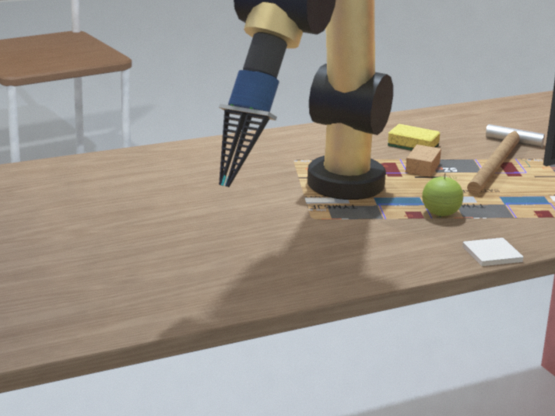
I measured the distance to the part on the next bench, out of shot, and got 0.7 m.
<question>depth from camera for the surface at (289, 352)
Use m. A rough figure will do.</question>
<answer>Approx. 2.9 m</answer>
